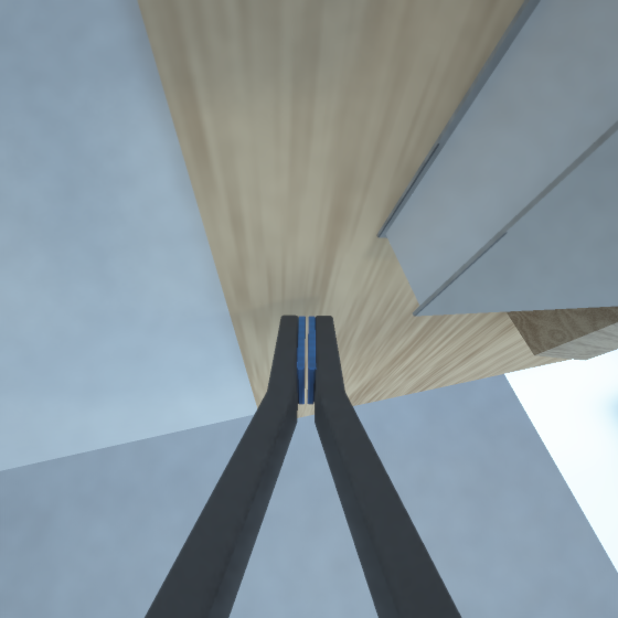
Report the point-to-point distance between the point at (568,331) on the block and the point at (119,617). I get 0.592 meters.
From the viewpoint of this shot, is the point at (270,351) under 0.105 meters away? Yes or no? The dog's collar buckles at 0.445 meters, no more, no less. No
